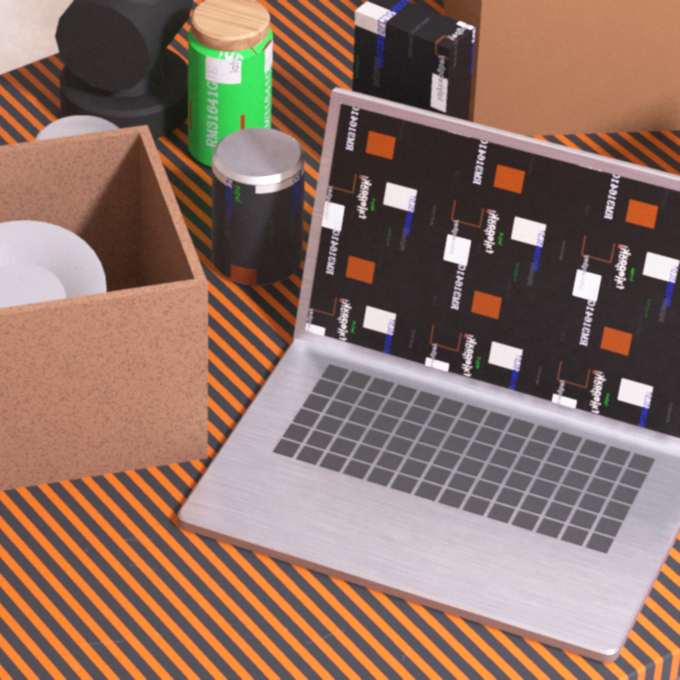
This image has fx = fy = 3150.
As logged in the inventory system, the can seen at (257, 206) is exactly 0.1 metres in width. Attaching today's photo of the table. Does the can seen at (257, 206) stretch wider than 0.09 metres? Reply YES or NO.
YES
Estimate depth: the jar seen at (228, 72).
about 3.56 metres
